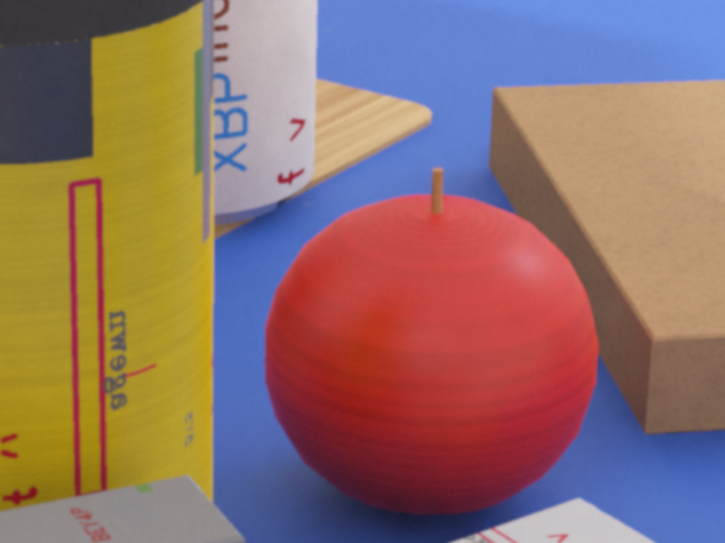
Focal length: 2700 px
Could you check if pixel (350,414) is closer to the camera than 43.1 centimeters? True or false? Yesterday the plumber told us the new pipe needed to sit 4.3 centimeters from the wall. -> false
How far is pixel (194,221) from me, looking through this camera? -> 49.5 centimeters
